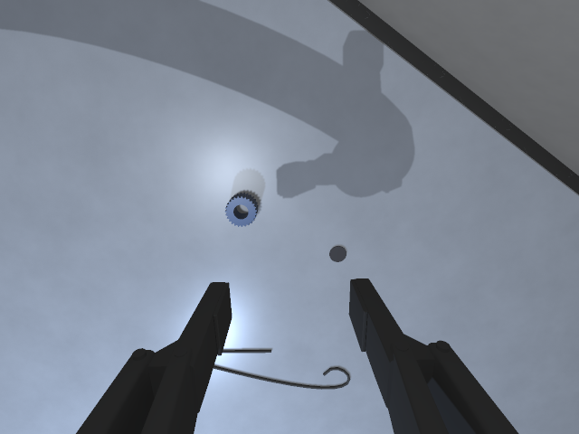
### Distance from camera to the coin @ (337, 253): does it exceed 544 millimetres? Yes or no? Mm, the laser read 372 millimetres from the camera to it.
no

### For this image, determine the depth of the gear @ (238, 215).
343 millimetres

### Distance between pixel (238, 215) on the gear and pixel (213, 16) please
205 millimetres

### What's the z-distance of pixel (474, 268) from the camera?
385 millimetres

